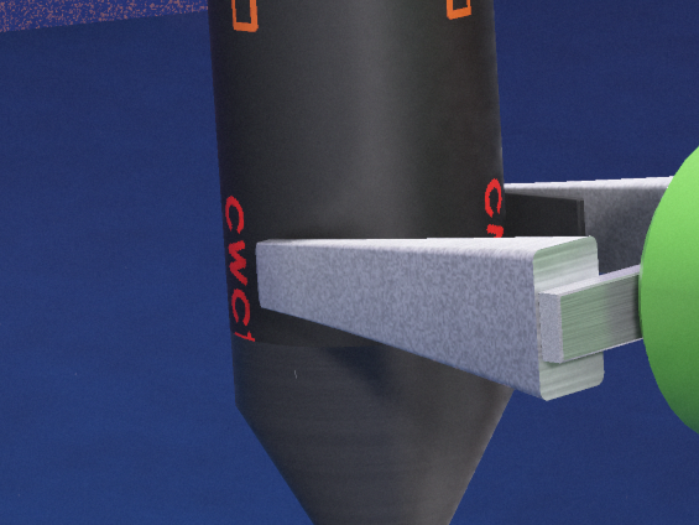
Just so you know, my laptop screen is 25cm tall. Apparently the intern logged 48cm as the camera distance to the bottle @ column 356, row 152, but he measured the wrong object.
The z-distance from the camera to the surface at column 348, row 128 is 112.1cm.
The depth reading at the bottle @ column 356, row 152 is 112.3cm.
